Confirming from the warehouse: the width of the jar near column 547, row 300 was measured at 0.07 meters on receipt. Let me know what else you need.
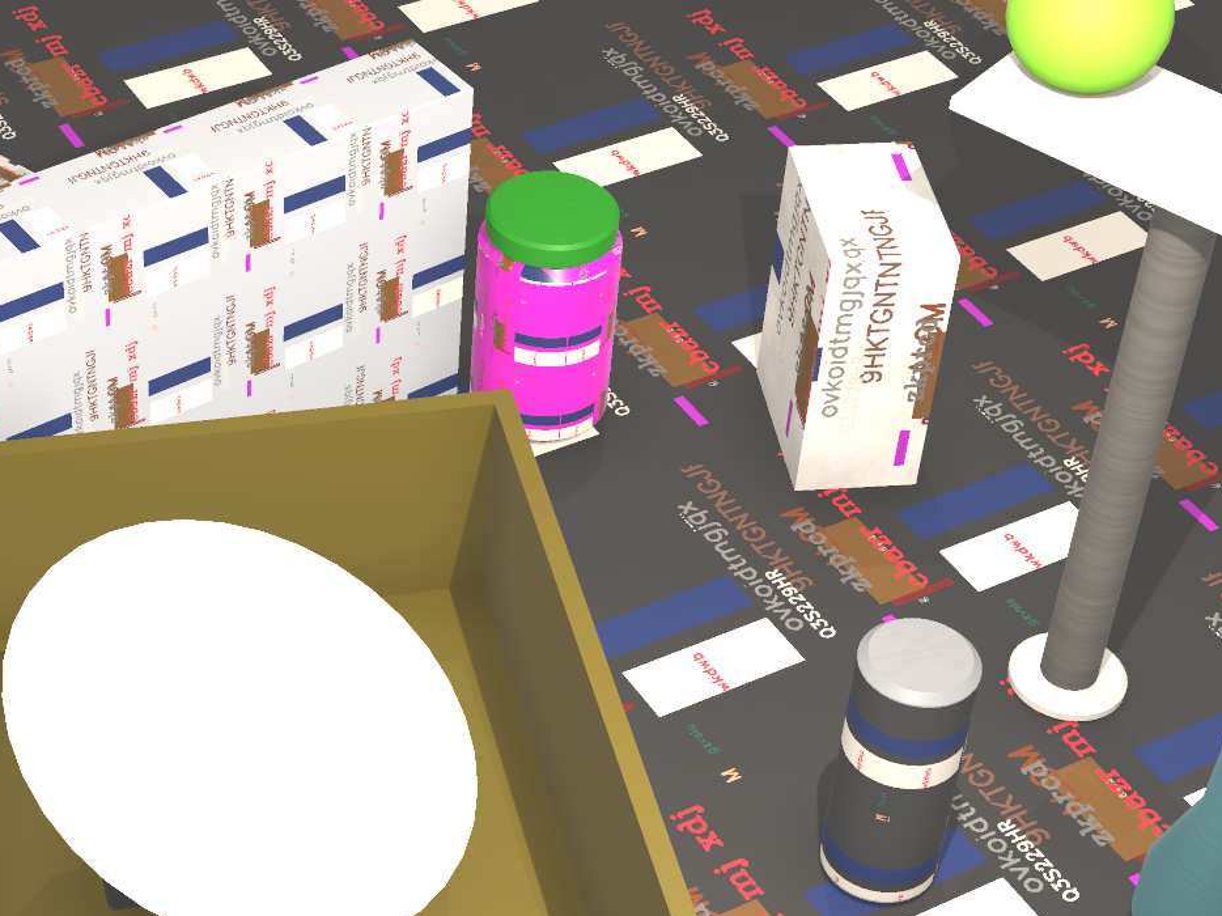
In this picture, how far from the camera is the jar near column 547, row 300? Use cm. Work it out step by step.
True size = 7.0 cm (given)
Edge pixels: (475, 302), (615, 310)
Size in the image = √((615 − 475)² + (310 − 302)²) = 140 px
Focal length ≈ 2900 px
Distance from the camera = focal length × true size / size in the image = 2900 × 7.0 / 140 = 145.0 cm
